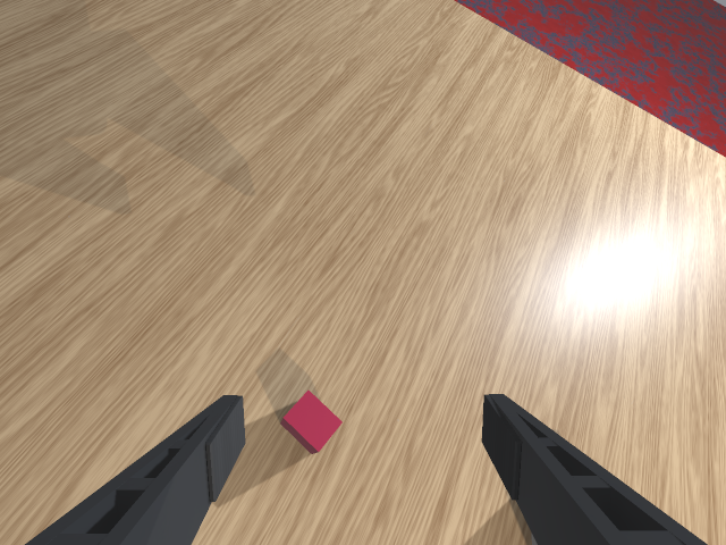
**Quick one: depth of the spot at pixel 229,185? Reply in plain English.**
The distance between the lens and the spot at pixel 229,185 is 32.3 cm.

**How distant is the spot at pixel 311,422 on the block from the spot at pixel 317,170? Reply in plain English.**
The straight-line distance between the spot at pixel 311,422 on the block and the spot at pixel 317,170 is 22.7 cm.

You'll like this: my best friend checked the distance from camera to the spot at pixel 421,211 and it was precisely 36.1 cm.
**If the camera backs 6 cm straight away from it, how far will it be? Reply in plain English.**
That comes to 42.1 cm.

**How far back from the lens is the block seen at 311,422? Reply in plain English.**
The camera is separated from the block seen at 311,422 by 22.2 cm.

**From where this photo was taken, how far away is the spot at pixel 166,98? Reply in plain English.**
The distance between the lens and the spot at pixel 166,98 is 34.8 cm.

